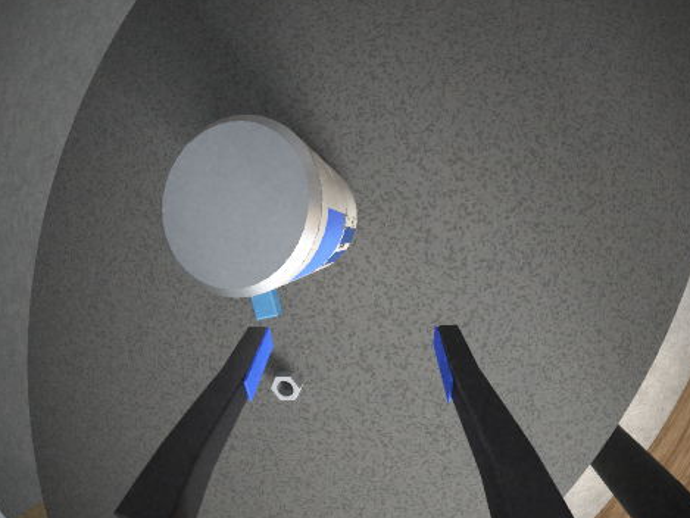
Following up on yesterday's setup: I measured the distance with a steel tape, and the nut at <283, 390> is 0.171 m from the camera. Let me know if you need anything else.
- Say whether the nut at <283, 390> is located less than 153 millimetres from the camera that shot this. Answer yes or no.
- no
